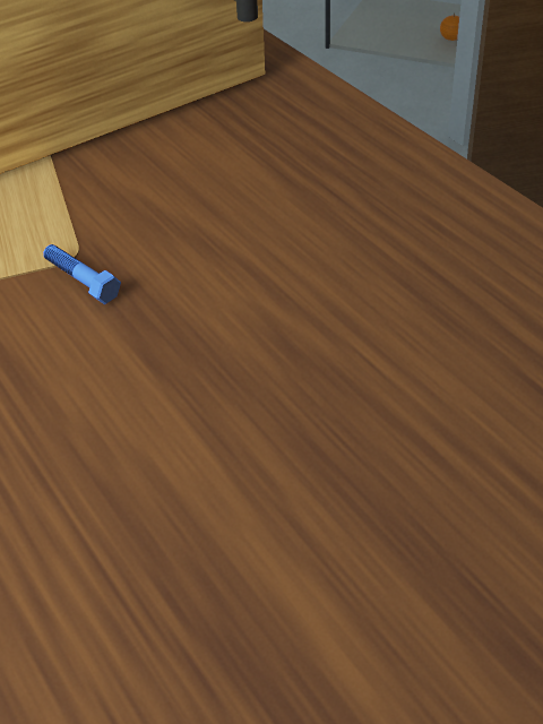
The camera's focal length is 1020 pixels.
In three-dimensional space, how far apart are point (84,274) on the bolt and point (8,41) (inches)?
~5.1 in
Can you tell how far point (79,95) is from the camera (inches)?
~20.7 in
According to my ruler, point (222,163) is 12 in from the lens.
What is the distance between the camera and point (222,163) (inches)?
12 in
